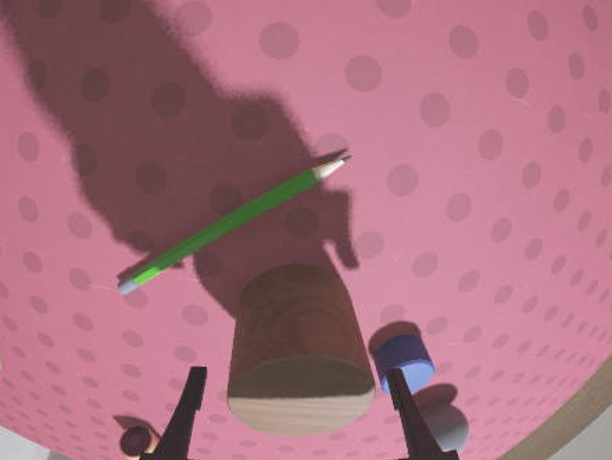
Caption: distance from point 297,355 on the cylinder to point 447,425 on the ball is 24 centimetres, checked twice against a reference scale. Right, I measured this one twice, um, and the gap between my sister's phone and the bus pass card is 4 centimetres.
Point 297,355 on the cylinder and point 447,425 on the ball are 24 centimetres apart.
